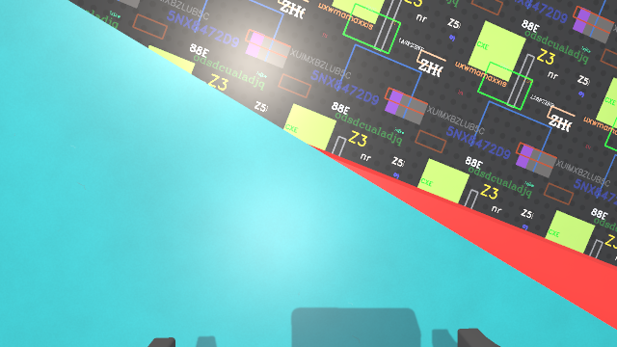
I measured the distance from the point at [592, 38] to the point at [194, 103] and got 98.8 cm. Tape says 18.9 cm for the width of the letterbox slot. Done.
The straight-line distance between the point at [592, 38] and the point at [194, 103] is 98.8 cm.
